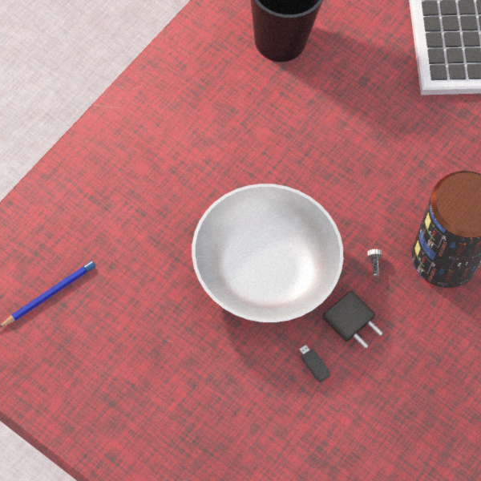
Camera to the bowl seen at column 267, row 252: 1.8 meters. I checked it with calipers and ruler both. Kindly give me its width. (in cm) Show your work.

Distance = 180.0 cm, as given
Edge pixels: (192, 252), (342, 252)
Size in pixels = 342 - 192 = 150 px
Focal length ~ 1530 px
Real size = distance * size in pixels / focal length = 180.0 * 150 / 1530 = 17.6 cm
